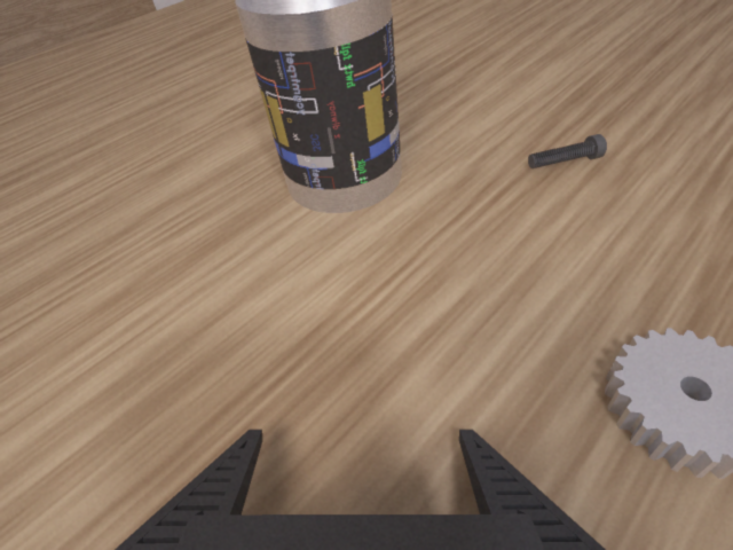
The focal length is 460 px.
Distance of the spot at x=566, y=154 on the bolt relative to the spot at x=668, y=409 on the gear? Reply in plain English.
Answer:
Just about 143 millimetres.
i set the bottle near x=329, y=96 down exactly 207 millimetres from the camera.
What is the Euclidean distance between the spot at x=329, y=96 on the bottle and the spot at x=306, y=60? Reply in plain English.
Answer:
Straight line: 18 millimetres.
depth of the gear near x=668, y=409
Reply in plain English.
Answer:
The depth is 148 millimetres.
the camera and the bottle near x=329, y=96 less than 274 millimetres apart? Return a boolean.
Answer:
True
